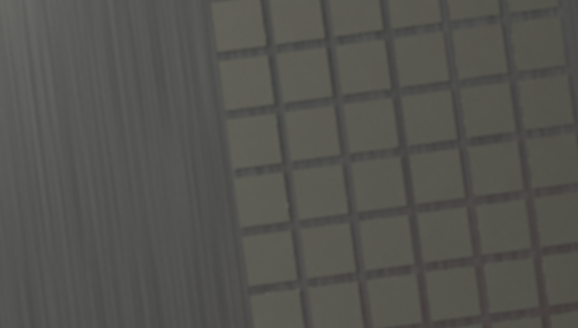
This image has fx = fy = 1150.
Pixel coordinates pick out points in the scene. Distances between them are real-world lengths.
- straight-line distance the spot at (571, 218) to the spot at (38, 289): 17.3 cm
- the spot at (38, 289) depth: 37.7 cm
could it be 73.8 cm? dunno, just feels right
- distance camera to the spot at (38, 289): 37.7 cm
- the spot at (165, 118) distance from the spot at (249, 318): 7 cm
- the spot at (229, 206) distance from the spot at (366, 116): 5.3 cm
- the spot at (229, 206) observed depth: 37.3 cm
